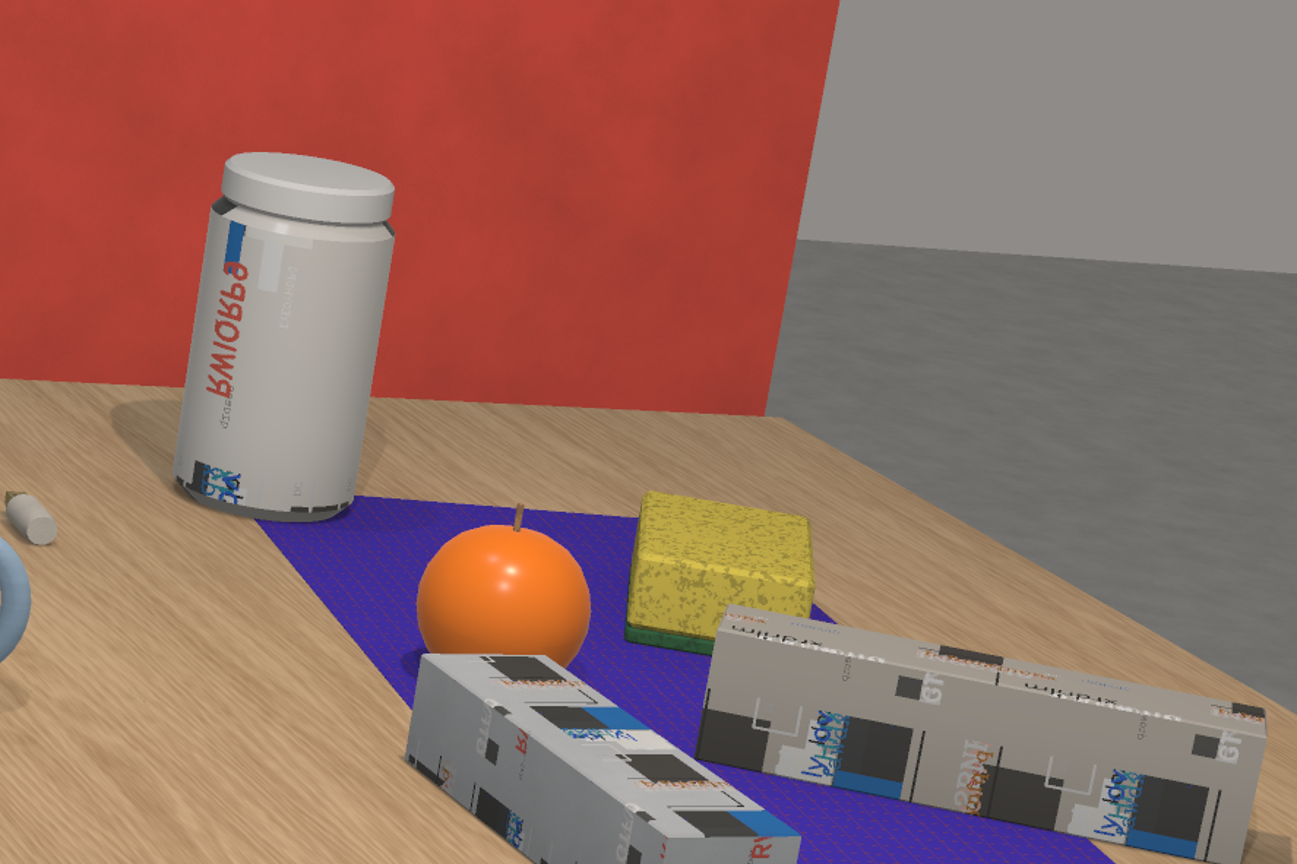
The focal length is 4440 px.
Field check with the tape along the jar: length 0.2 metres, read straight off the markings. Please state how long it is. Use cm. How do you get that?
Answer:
Real span = 20.0 cm (your figure)
No estimate is needed, so the answer is 20.0 cm.
